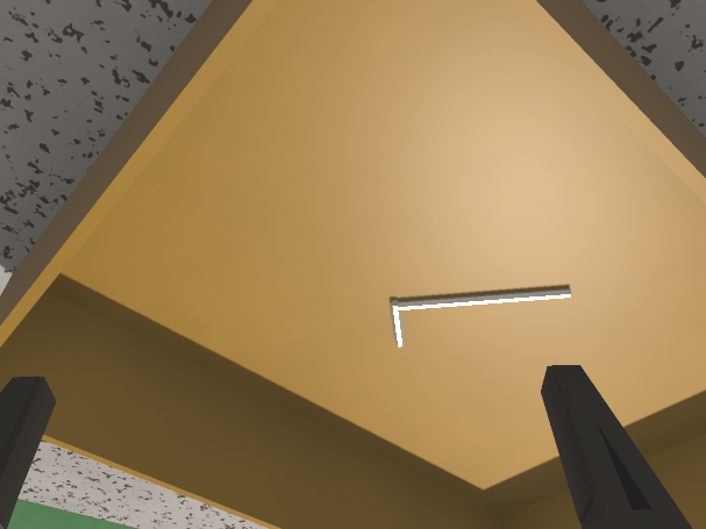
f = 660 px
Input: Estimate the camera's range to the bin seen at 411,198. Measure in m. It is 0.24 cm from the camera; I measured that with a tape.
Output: 0.24 cm can't be right. It looks like about 0.238 m.
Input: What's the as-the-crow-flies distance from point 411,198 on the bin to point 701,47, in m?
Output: about 0.1 m
